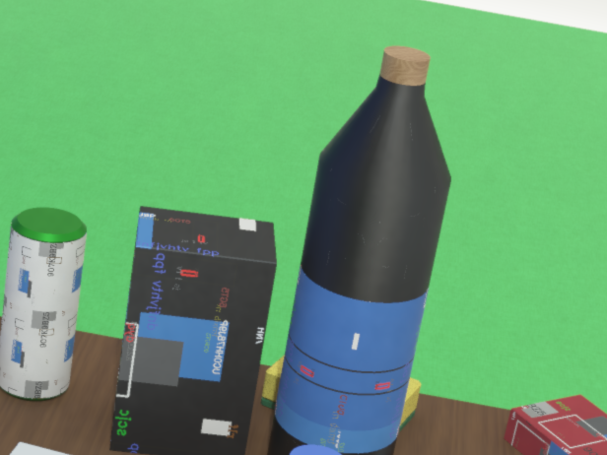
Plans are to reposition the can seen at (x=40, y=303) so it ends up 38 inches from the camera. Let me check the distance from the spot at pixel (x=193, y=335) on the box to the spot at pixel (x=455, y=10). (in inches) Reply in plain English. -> A string stretched from the spot at pixel (x=193, y=335) on the box to the spot at pixel (x=455, y=10) would measure 173.9 inches.
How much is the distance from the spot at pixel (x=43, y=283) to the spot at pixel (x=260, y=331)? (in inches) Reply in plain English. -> Going straight from the spot at pixel (x=43, y=283) to the spot at pixel (x=260, y=331) covers 6.3 inches.
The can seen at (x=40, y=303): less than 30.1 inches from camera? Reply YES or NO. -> NO.
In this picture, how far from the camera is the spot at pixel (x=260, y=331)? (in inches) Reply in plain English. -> The camera depth at the spot at pixel (x=260, y=331) is 43.4 inches.
